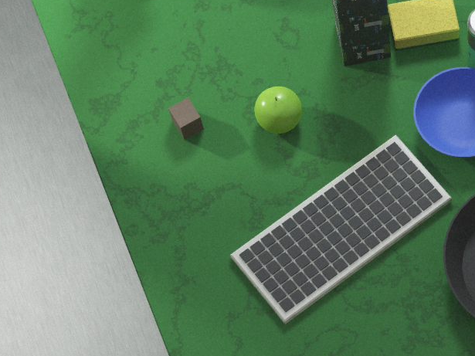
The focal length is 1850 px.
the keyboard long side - 1 ft
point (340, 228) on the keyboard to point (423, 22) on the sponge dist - 1.1 ft
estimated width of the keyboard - 0.4 ft
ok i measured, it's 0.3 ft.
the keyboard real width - 0.3 ft
